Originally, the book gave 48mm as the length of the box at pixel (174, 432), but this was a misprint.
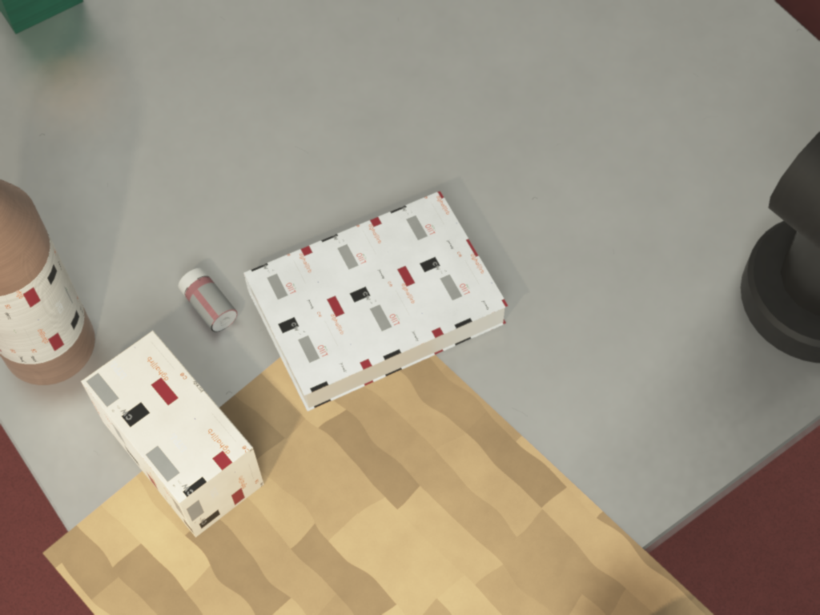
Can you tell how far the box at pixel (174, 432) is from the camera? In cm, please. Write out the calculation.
True span: about 14.6 cm
Endpoints: (115, 356), (235, 506)
Span in pixels = sqrt((235 - 115)^2 + (506 - 356)^2) = 192 px
Focal length: about 1330 px
Distance = focal length * true span / span in pixels = 1330 * 14.6 / 192 = 101.1 cm
